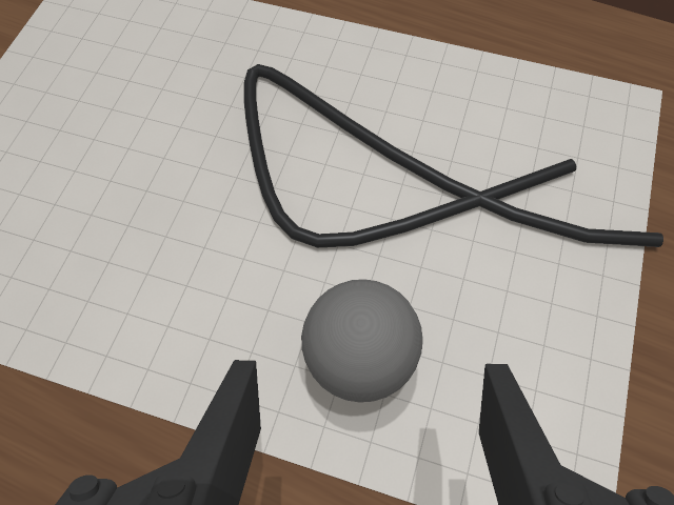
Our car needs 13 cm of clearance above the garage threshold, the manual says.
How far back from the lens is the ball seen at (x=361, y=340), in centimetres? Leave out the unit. 17.3
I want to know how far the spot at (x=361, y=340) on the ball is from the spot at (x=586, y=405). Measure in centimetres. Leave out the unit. 9.4
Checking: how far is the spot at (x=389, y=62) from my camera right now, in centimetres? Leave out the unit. 27.2
